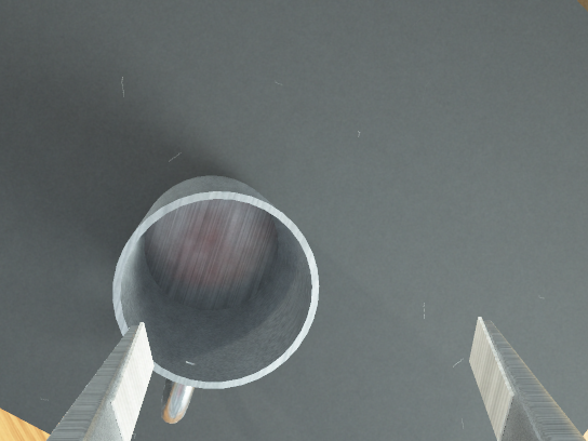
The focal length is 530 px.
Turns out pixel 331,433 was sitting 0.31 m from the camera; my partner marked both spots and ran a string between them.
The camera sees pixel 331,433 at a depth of 0.31 m.
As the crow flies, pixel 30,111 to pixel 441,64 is 0.21 m.
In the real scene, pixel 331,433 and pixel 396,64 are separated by 0.21 m, point to point.
